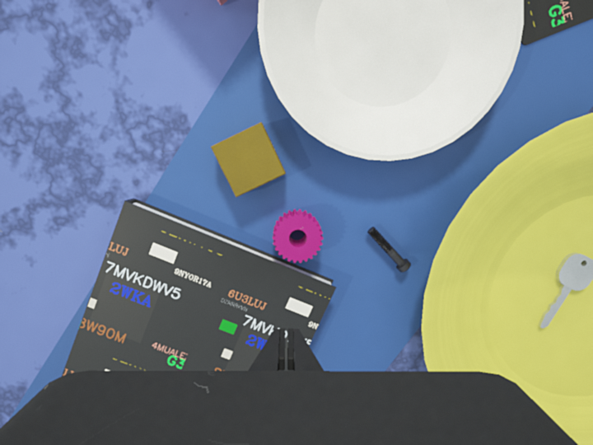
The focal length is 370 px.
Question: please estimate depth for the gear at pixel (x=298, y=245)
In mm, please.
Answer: ~228 millimetres

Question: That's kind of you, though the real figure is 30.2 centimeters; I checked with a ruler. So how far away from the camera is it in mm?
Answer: 302 millimetres

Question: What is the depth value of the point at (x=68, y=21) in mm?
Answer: ~289 millimetres

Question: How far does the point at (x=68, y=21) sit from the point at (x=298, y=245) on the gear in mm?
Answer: ~253 millimetres

